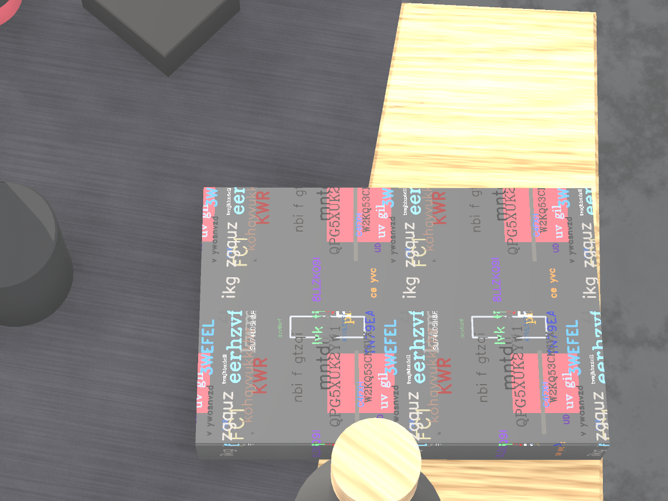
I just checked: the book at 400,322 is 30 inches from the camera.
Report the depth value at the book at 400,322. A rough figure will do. 30 inches
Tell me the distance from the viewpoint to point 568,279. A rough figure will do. 30 inches
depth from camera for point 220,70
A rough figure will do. 33 inches
